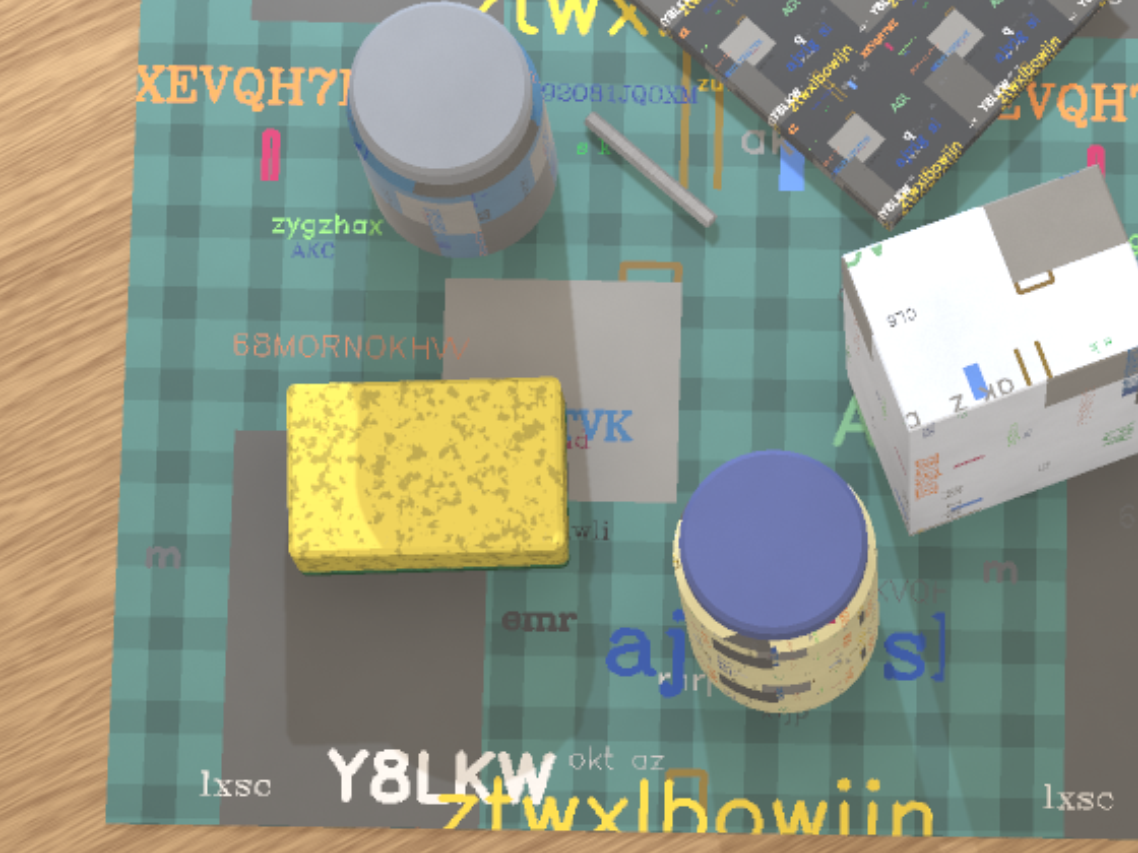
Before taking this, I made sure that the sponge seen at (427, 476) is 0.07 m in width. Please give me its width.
0.07 m
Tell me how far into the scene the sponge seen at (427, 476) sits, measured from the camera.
1.85 m
